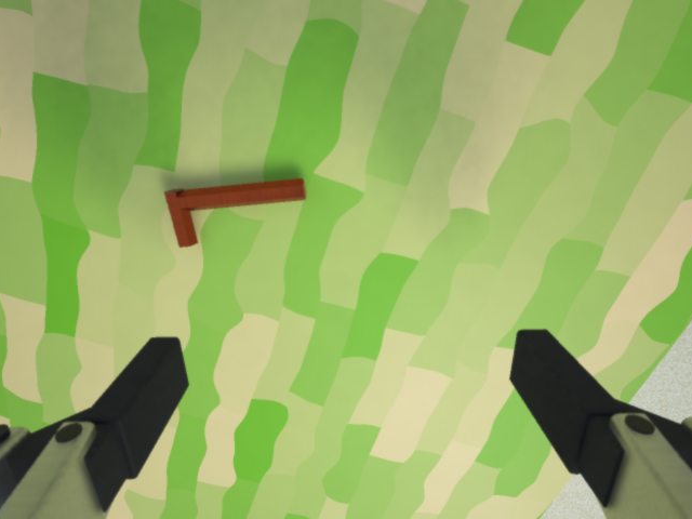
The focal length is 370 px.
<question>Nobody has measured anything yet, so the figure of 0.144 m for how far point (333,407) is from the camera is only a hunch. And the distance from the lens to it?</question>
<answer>about 0.176 m</answer>
